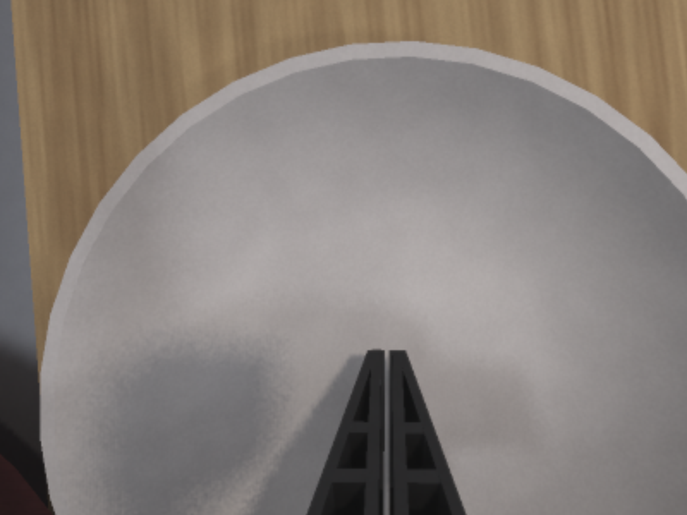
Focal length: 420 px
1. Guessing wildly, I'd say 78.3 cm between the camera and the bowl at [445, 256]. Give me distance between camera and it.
Roughly 10.4 cm.
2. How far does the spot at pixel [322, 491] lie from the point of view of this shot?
It's roughly 6.7 cm from the lens.
